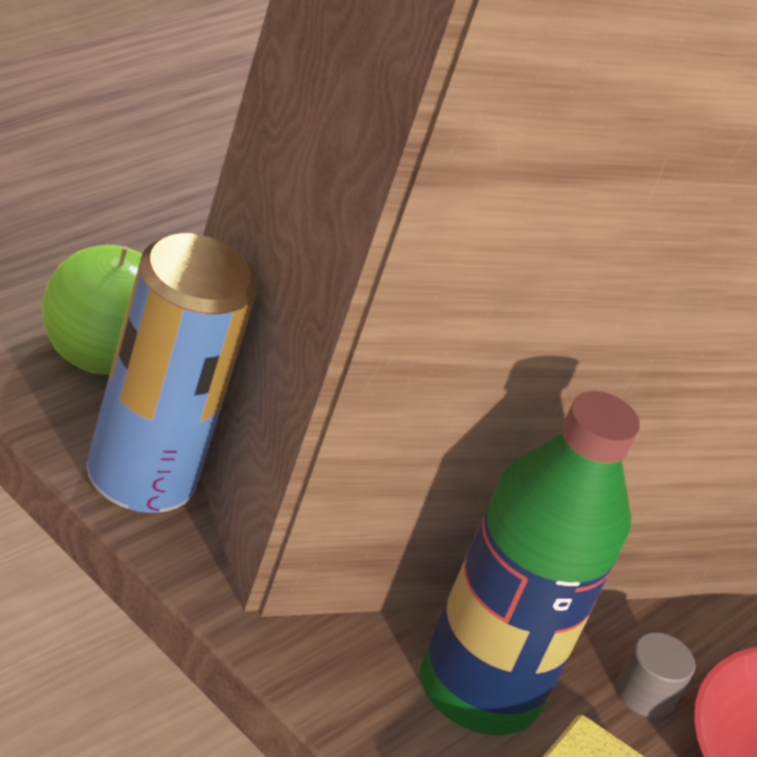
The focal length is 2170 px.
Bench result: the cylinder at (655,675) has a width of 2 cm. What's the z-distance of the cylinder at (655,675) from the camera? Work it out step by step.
Actual size: about 2.0 cm (your figure)
Endpoints: (627, 660), (683, 690)
Size in the image = sqrt((683 - 627)^2 + (690 - 660)^2) = 64 px
Depth = focal length * actual size / size in the image = 2170 * 2.0 / 64 = 67.8 cm
